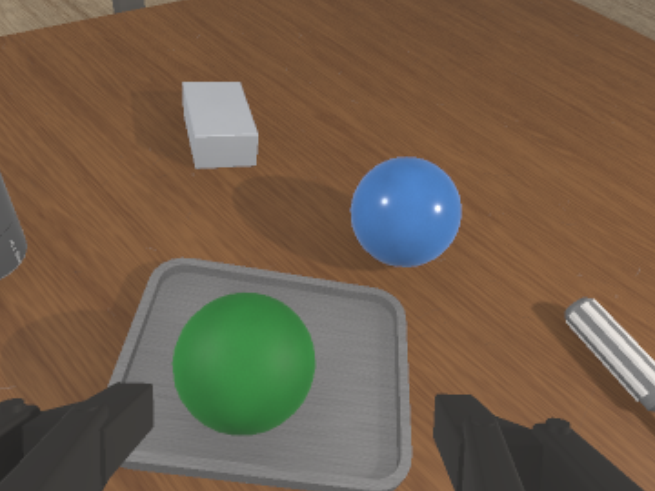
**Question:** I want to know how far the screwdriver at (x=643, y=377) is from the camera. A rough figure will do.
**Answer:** 0.3 m.

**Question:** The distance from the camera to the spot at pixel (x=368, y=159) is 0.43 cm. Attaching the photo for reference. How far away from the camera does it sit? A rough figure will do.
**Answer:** 0.43 cm can't be right. It looks like about 0.43 m.

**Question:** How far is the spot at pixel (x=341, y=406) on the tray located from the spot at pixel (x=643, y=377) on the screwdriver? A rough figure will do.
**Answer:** 0.18 m.

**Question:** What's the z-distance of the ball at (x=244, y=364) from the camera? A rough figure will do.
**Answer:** 0.21 m.

